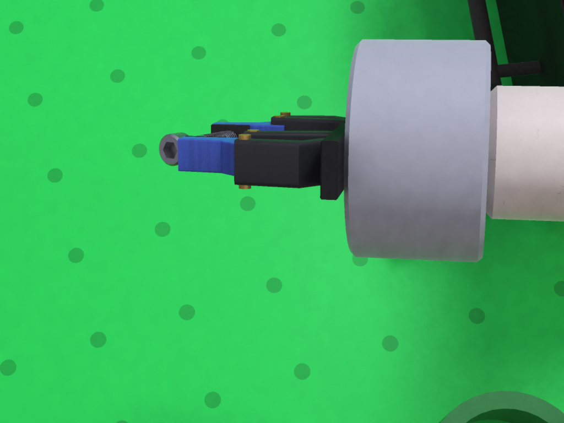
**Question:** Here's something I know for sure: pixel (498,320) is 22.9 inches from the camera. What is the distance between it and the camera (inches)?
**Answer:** 22.9

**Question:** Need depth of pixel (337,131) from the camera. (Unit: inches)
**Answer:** 13.1

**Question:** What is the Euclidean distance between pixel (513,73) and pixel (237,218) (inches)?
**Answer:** 7

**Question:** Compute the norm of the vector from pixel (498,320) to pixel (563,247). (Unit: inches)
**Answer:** 2.3

